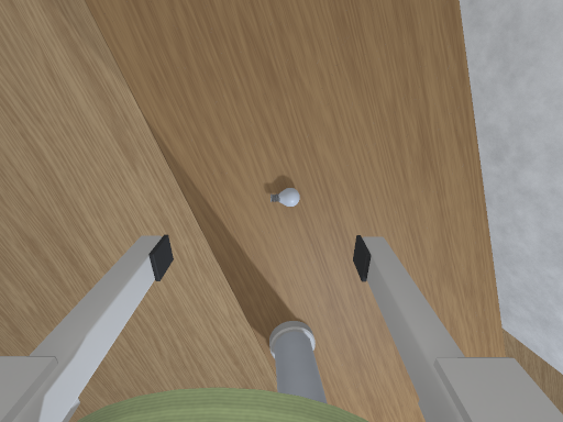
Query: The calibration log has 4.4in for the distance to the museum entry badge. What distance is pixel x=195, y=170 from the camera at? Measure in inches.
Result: Estimated at 16.3in.
